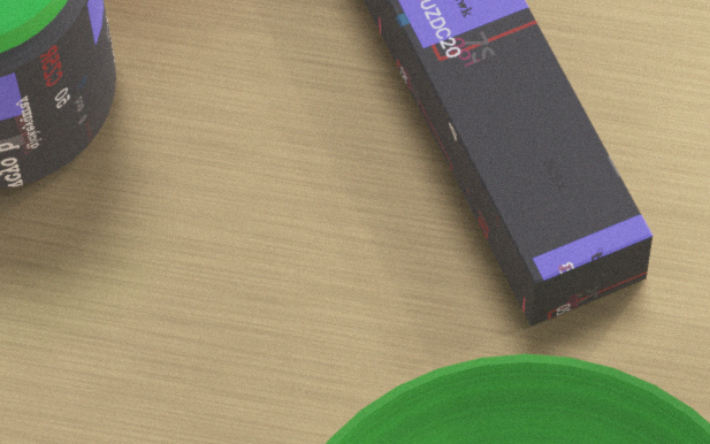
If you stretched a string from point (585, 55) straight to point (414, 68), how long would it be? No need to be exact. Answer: 7 cm.
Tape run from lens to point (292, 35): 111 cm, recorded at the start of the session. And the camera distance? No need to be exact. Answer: 111 cm.
